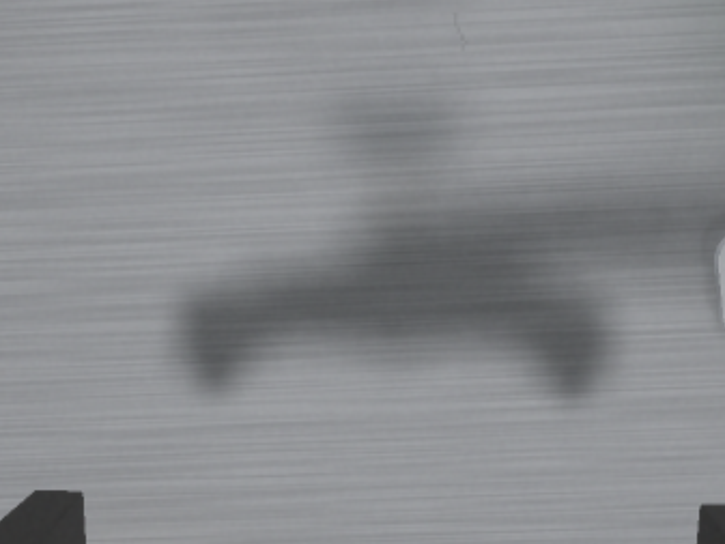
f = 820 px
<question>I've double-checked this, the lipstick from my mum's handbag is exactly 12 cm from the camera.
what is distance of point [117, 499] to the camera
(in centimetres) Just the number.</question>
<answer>20.8</answer>
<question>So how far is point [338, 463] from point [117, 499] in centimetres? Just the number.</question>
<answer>5.7</answer>
